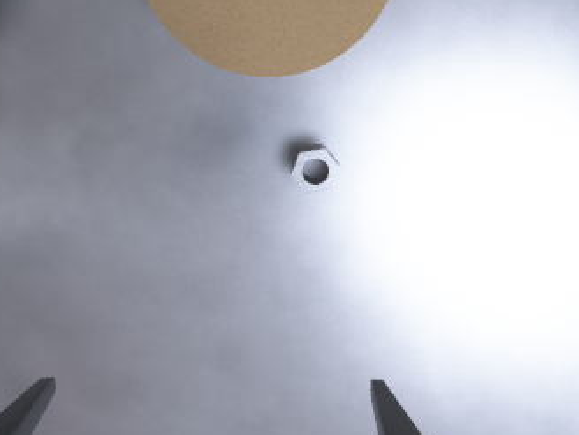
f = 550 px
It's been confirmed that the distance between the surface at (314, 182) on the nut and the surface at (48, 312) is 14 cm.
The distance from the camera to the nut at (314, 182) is 23.5 cm.
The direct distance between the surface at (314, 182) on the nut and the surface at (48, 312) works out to 14 cm.
